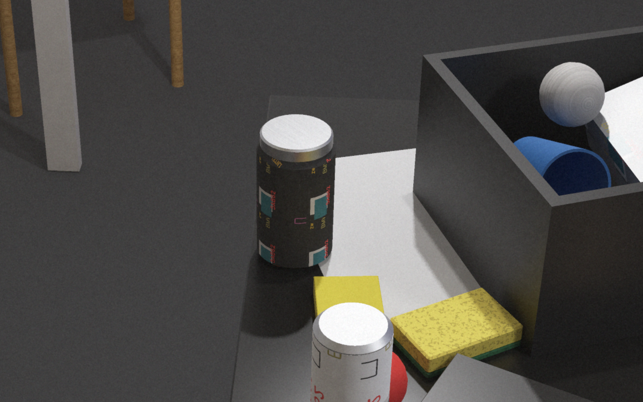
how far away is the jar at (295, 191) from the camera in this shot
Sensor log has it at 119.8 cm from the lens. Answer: Relative to the camera, the jar at (295, 191) sits at a depth of 119.8 cm.
